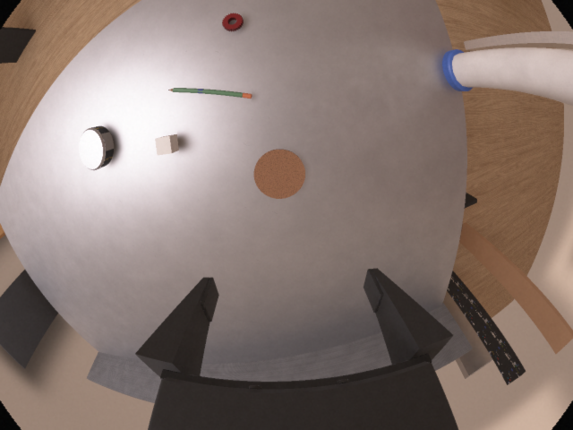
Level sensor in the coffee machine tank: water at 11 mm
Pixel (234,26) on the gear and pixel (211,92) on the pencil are 116 mm apart.
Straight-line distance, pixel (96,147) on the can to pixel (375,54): 520 mm.
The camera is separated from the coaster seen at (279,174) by 347 mm.
